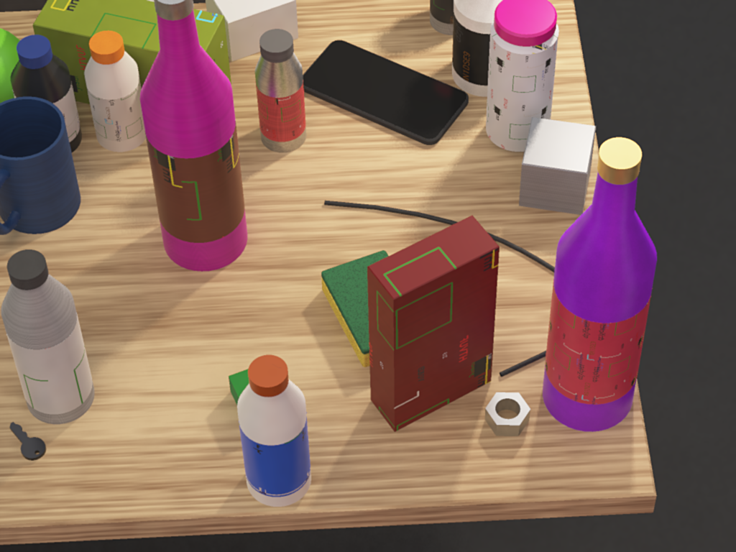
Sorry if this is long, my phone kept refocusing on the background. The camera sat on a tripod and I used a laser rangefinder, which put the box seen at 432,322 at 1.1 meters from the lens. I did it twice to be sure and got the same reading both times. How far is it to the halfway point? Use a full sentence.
That would be 0.55 meters.
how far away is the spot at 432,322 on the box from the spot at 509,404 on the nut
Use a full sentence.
Taking depth into account, the spot at 509,404 on the nut and the spot at 432,322 on the box are 0.1 meters apart.
